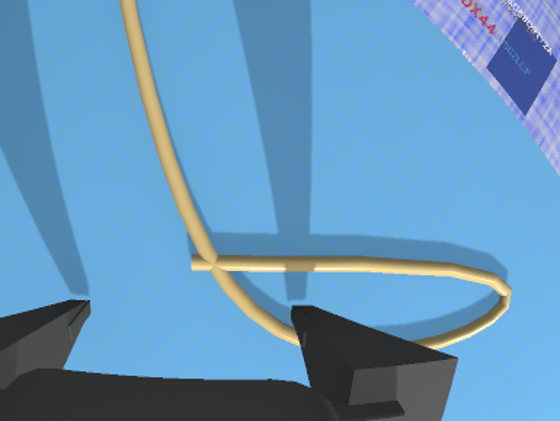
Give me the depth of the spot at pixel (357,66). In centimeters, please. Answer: 14.9
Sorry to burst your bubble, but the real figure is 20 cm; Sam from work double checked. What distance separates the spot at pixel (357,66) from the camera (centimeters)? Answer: 20
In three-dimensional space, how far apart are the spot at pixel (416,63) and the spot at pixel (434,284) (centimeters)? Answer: 11.9
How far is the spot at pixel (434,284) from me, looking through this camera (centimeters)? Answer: 22.5
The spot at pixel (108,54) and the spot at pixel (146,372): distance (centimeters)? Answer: 16.7
